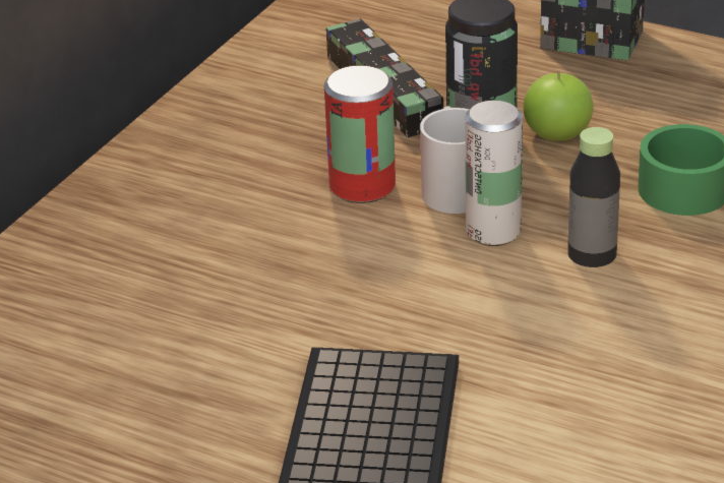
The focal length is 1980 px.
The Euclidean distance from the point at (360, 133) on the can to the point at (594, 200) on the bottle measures 0.8 ft.
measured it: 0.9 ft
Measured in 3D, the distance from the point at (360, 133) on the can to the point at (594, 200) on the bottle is 0.9 ft.
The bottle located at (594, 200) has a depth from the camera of 6.7 ft.
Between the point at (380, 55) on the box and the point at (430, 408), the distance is 2.1 ft.
